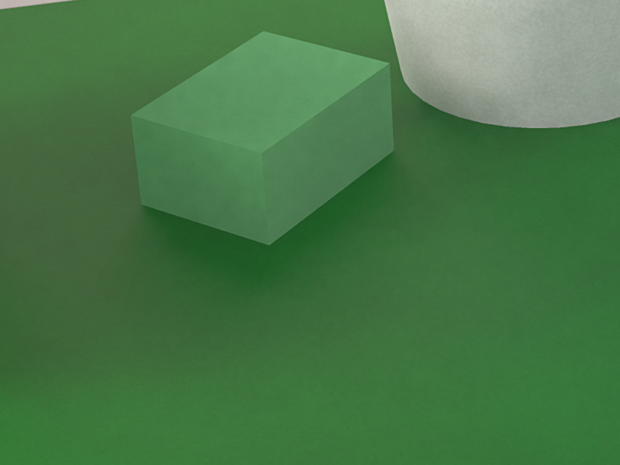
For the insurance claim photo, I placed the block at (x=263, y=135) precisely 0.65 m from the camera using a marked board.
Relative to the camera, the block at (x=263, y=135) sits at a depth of 0.65 m.
